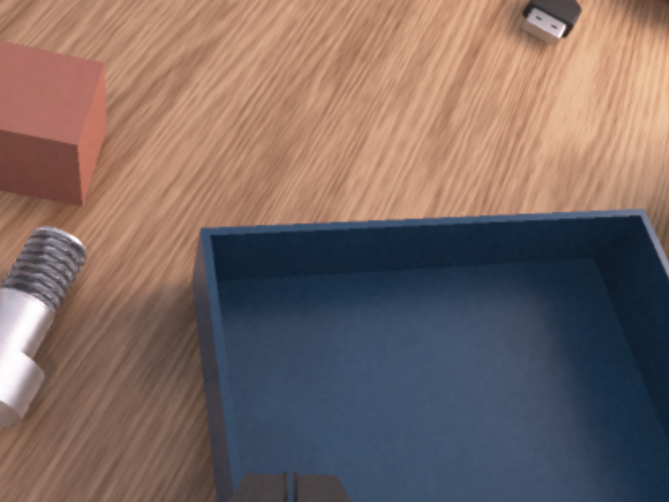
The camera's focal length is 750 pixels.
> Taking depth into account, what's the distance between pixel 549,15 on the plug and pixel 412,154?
My estimate is 12 cm.
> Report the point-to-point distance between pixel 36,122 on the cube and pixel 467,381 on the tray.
I'd say 17.2 cm.
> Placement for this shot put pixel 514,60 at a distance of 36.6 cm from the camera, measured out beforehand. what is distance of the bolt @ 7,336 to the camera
21.6 cm from the camera.
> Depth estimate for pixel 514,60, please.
36.6 cm.
